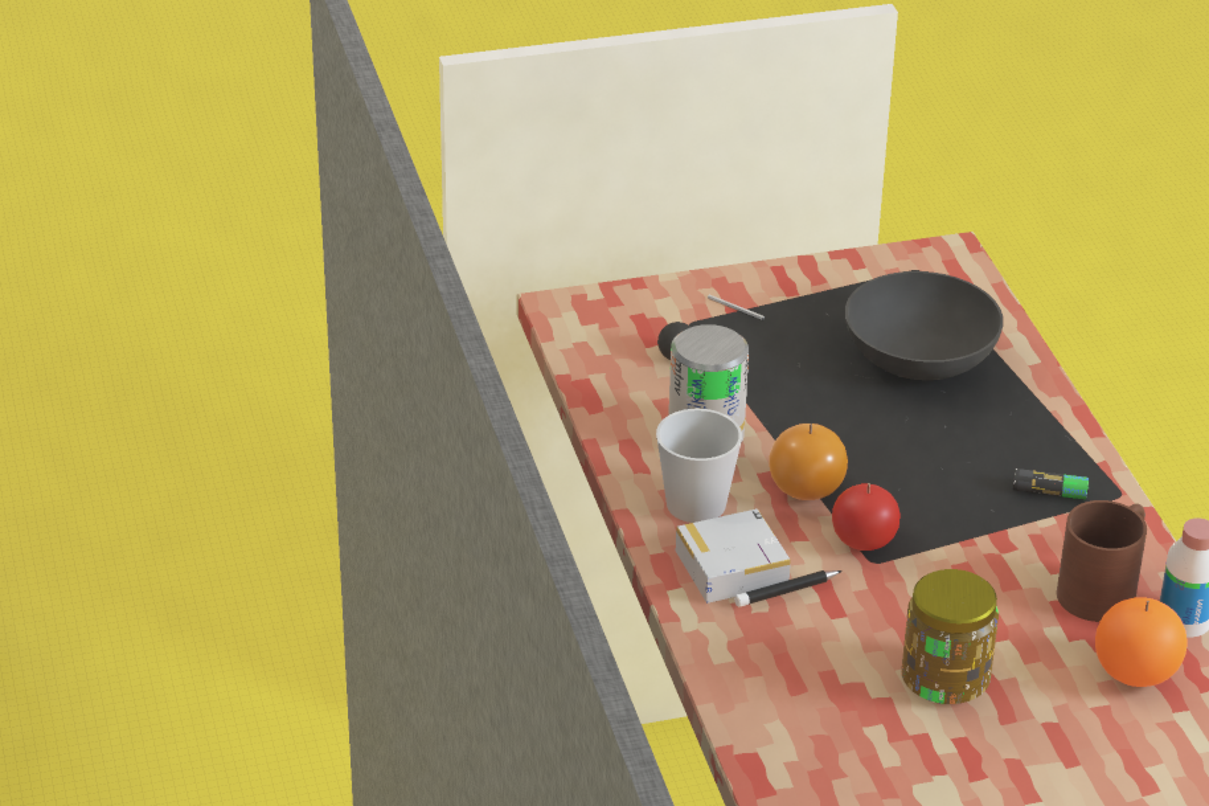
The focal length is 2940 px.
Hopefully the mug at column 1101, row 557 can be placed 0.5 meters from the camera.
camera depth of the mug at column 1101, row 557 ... 2.61 meters.
